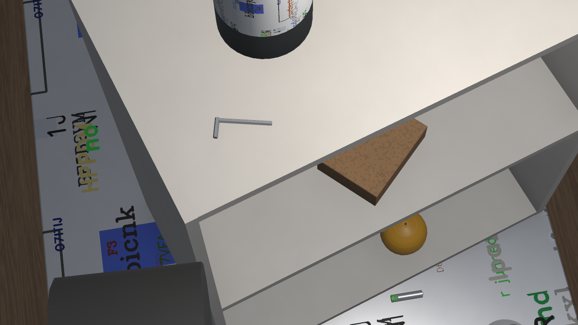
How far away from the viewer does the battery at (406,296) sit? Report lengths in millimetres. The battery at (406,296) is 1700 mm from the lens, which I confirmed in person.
1700 mm.

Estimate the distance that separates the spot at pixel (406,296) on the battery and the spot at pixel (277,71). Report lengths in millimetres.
Roughly 712 mm.

